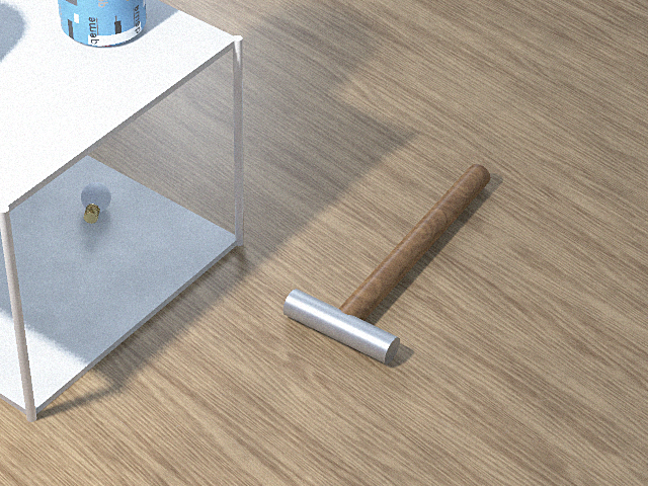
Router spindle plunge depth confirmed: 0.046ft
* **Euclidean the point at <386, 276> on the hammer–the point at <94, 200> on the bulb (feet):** 1
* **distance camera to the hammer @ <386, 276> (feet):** 5.2
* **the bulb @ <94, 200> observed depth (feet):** 5.4
